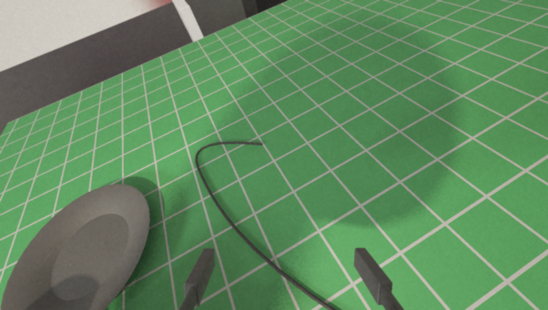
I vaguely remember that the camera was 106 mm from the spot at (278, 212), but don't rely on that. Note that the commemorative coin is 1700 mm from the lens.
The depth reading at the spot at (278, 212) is 218 mm.
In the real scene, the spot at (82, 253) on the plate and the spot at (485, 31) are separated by 636 mm, point to point.
